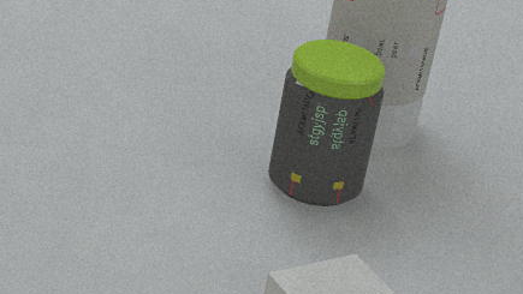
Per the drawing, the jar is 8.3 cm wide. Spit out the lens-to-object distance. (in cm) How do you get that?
Actual size = 8.3 cm, as given
Edges: (279, 114), (374, 131)
Size in pixels = sqrt((374 - 279)^2 + (131 - 114)^2) = 97 px
Focal length: about 1390 px
Depth = focal length * actual size / size in pixels = 1390 * 8.3 / 97 = 118.9 cm
